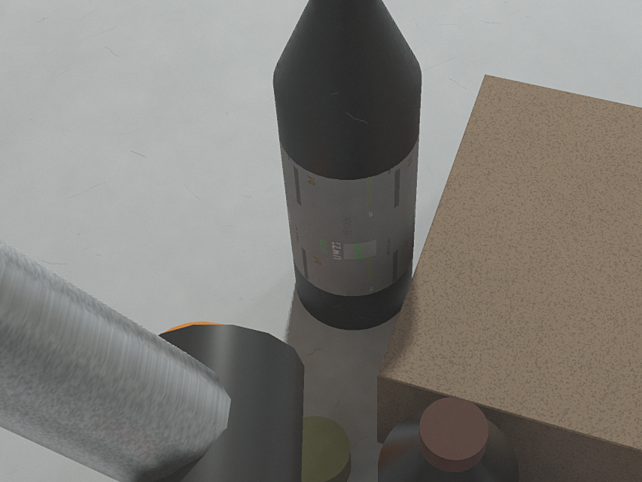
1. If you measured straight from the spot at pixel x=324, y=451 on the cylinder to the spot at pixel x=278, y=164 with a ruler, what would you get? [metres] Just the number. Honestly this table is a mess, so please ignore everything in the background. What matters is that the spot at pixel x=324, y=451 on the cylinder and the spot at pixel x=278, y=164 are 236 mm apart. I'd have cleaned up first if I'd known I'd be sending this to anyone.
0.236
